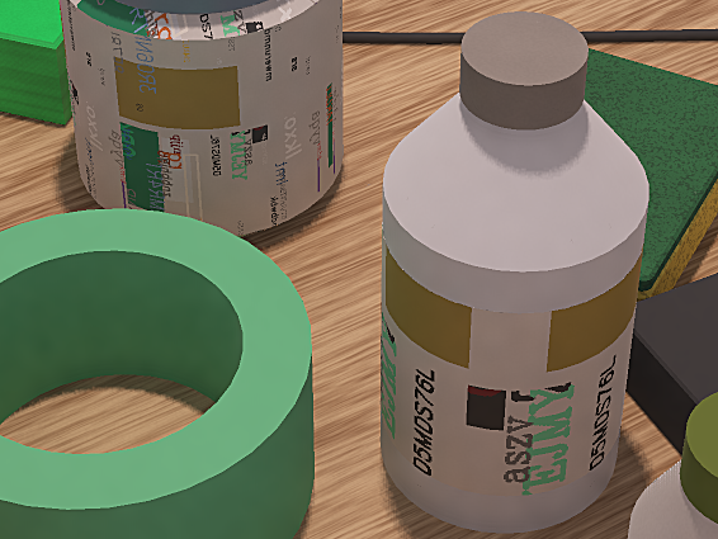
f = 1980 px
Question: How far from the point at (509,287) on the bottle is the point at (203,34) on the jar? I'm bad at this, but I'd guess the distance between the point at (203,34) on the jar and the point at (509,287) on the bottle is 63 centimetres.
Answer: 14 centimetres

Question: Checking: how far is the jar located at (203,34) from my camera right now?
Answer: 56.4 centimetres

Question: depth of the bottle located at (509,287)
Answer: 47.3 centimetres

